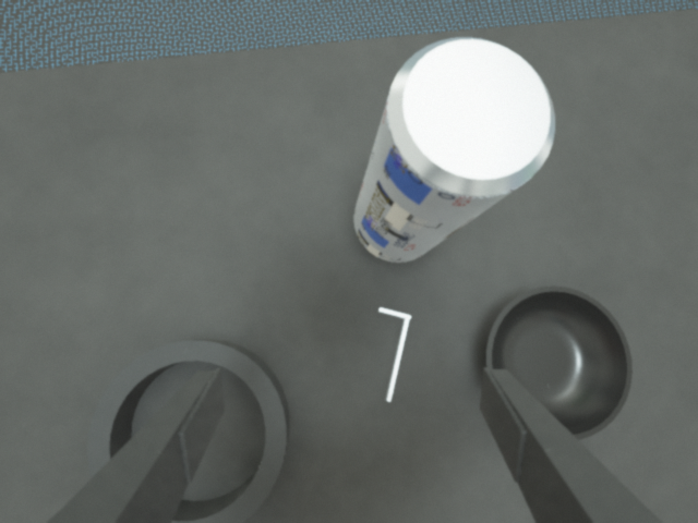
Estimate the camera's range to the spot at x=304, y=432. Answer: Approximately 23.1 cm.
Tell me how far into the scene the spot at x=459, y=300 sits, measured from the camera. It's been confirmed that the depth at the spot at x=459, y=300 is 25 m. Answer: It looks closer to 25 cm, so I'd double-check that 25 m.
